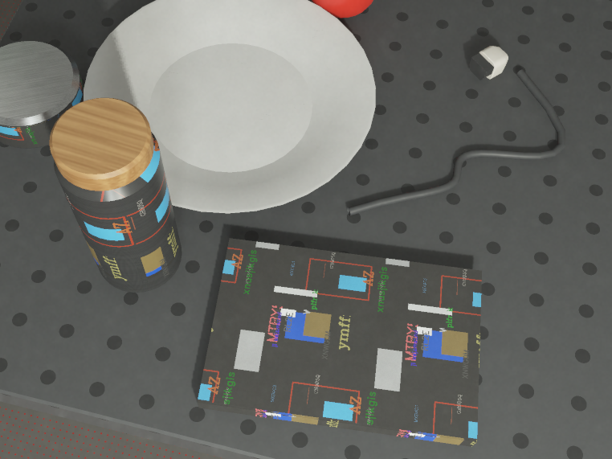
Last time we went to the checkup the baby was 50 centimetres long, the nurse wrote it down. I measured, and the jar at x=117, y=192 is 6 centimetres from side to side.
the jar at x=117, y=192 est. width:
6 centimetres
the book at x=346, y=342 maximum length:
18 centimetres
